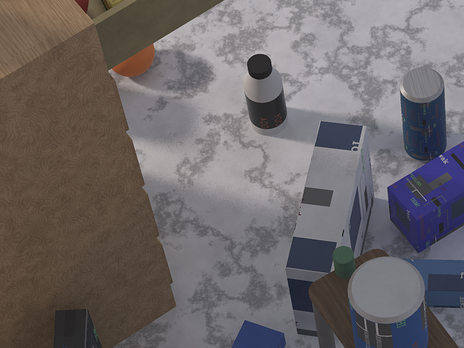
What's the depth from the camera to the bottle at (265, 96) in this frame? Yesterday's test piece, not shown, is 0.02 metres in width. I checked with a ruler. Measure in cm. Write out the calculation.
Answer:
Real size ≈ 4.7 cm
Edges: (245, 97), (283, 91)
Size in the image = √((283 - 245)² + (97 - 91)²) = 38 px
Focal length ≈ 1870 px
Depth = focal length · real size / size in the image = 1870 · 4.7 / 38 = 231.3 cm
